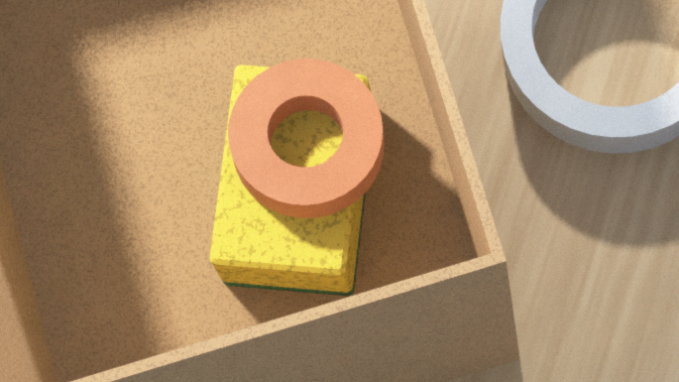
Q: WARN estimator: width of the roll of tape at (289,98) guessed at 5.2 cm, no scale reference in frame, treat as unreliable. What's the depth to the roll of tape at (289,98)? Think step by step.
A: Actual size ≈ 6.5 cm
Edge pixels: (229, 147), (381, 130)
Size in pixels = √((381 − 229)² + (147 − 130)²) = 153 px
Focal length ≈ 2500 px
Depth = focal length × actual size / size in pixels = 2500 × 6.5 / 153 = 106.2 cm
